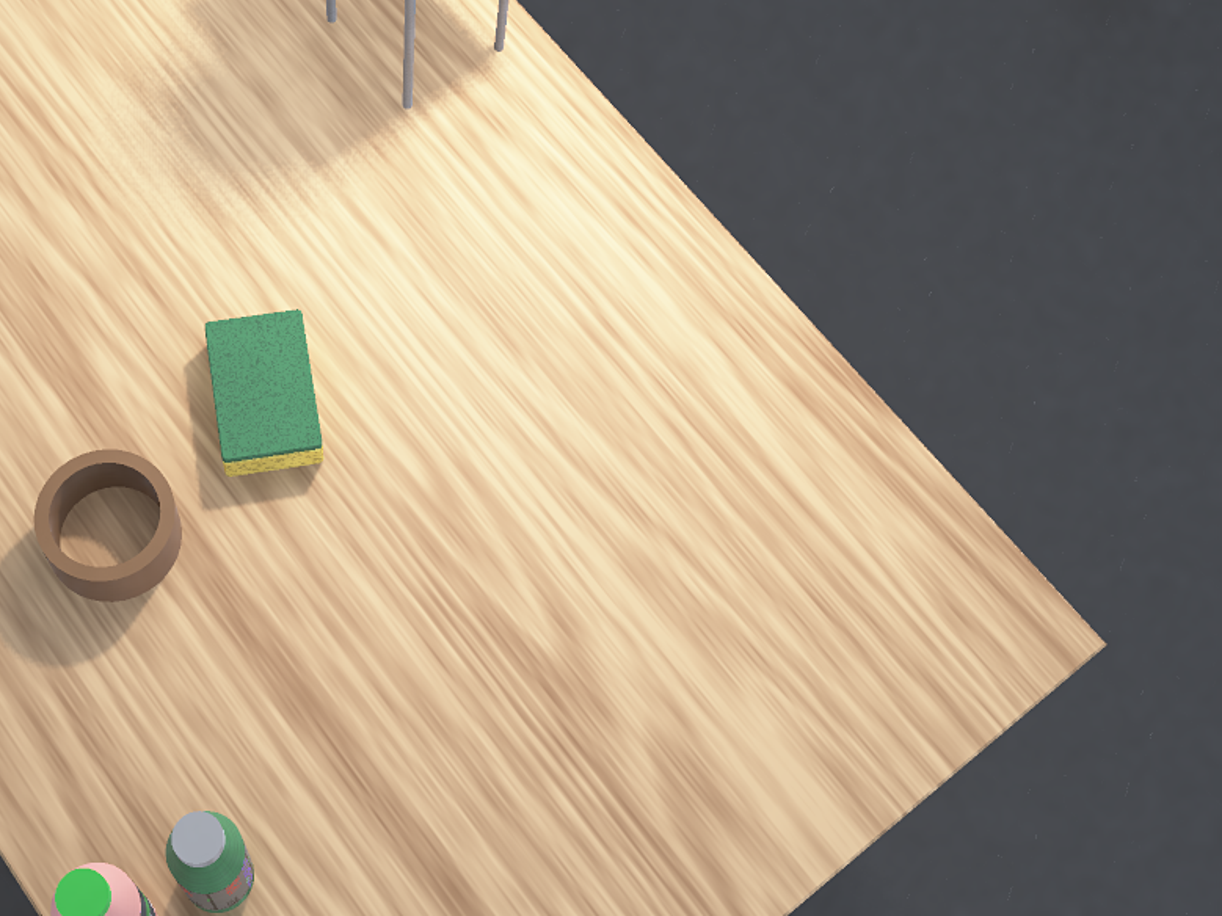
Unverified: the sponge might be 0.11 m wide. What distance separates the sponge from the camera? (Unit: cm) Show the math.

Real size: about 7.1 cm
Edge pixels: (214, 399), (312, 385)
Size in the image = sqrt((312 - 214)^2 + (399 - 385)^2) = 99 px
Focal length: about 1760 px
Depth = focal length * real size / size in the image = 1760 * 7.1 / 99 = 126.2 cm
